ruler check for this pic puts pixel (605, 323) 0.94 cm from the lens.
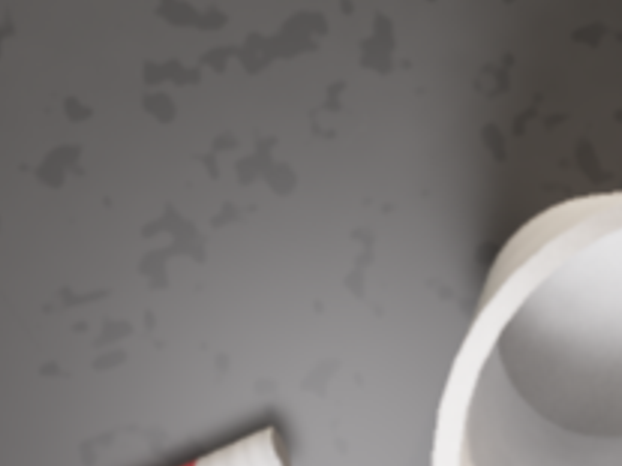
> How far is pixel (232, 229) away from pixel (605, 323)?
7.6 cm
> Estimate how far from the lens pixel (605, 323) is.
That 0.94 cm doesn't fit this picture. I'd estimate 20.5 cm.
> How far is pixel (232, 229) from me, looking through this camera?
The depth is 21.3 cm.
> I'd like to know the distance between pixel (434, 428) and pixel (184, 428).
5 cm or so.
